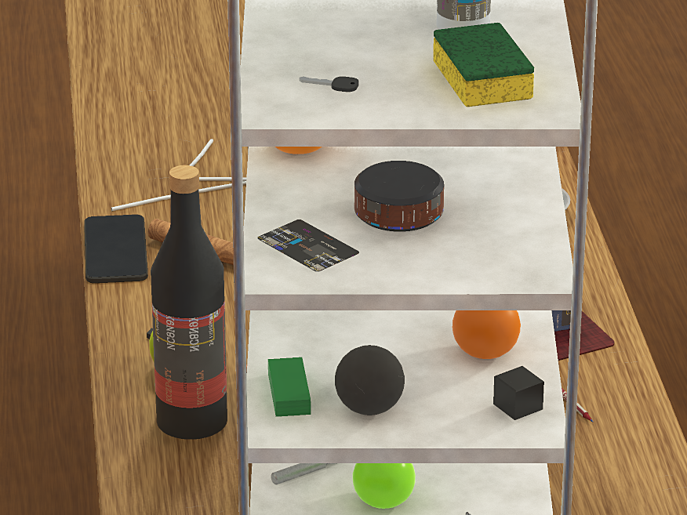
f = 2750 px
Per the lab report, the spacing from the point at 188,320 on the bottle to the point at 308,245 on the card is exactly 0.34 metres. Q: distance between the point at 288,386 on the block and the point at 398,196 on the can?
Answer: roughly 0.23 metres
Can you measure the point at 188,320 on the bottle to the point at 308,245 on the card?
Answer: 0.34 metres
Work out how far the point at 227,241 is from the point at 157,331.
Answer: roughly 0.46 metres
